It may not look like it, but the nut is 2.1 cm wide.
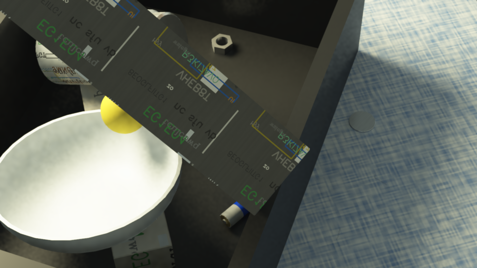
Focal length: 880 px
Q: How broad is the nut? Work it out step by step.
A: True size = 2.1 cm (from the question)
No estimate is needed, so the answer is 2.1 cm.
